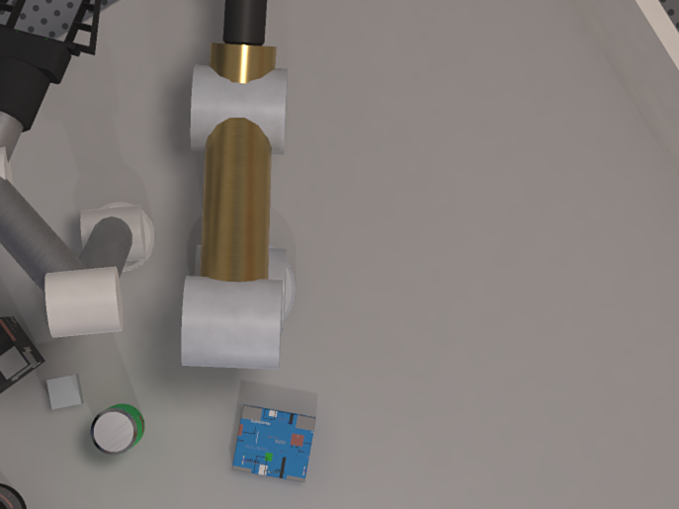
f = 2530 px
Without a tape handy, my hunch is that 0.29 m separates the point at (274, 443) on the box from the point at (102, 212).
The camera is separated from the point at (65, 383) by 2.95 m.
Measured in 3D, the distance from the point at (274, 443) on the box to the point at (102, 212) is 0.35 m.
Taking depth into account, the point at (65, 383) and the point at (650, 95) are 0.75 m apart.
